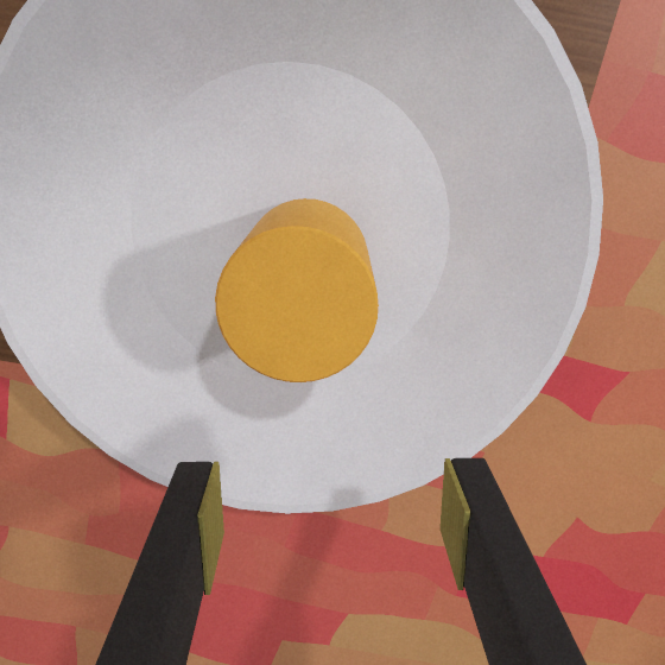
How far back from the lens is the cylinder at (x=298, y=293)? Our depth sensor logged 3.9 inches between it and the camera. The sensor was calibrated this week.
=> 3.9 inches
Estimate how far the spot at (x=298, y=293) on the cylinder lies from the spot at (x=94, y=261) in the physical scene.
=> 2.2 inches
